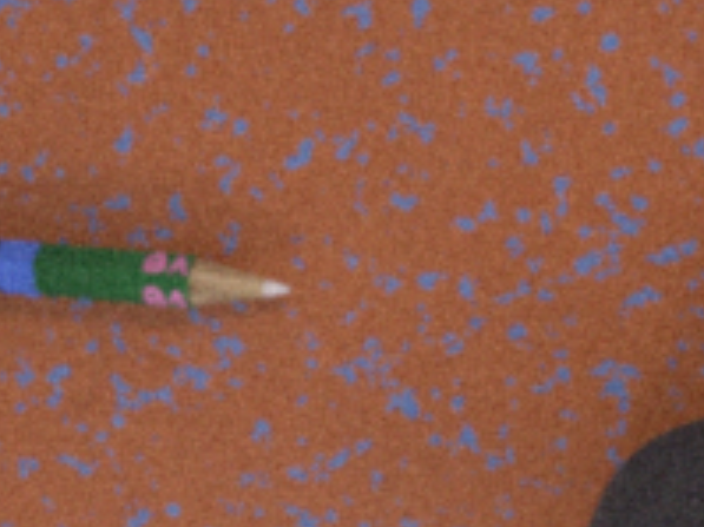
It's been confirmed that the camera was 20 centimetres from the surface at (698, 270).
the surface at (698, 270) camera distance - 20 centimetres
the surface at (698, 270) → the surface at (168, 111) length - 9 centimetres
